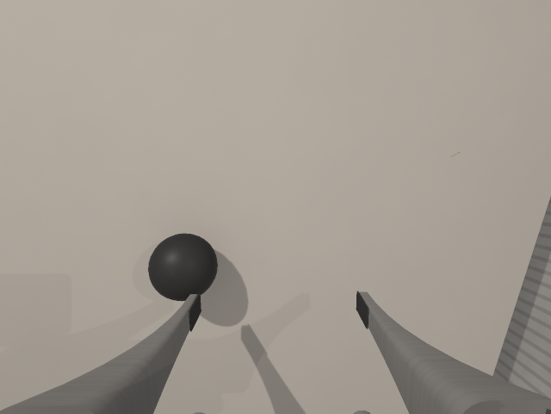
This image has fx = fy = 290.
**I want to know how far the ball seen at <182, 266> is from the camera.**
14.3 centimetres.

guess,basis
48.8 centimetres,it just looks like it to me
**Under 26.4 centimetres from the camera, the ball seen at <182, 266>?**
Yes.

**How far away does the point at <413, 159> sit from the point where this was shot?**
17.4 centimetres.

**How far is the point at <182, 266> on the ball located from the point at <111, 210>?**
7 centimetres.

